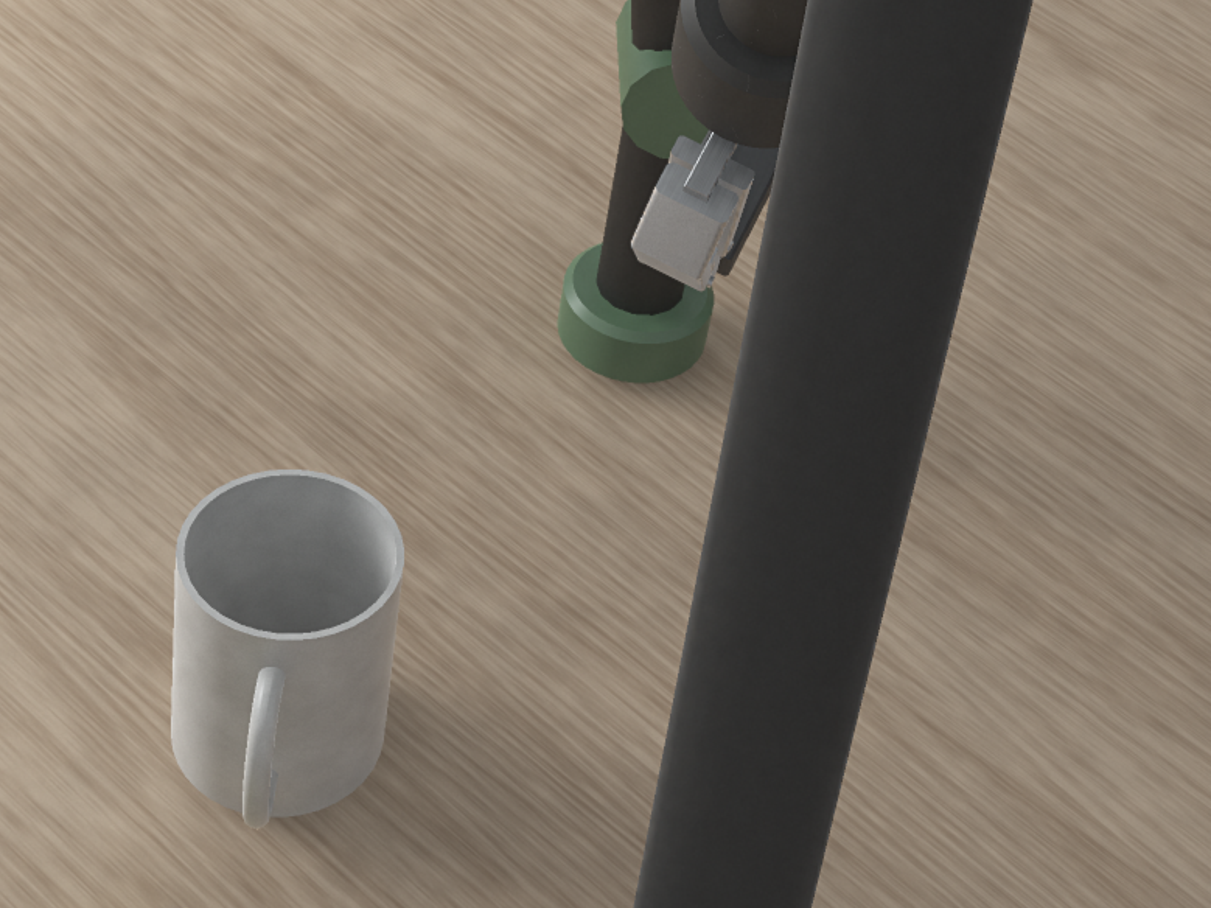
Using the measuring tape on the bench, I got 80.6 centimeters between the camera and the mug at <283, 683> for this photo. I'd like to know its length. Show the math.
Distance from the camera = 80.6 cm (your figure)
Edge pixels: (282, 816), (292, 469)
Size in pixels = √((292 − 282)² + (816 − 469)²) = 347 px
Focal length ≈ 2590 px
True size = distance from the camera × size in pixels / focal length = 80.6 × 347 / 2590 = 10.8 cm
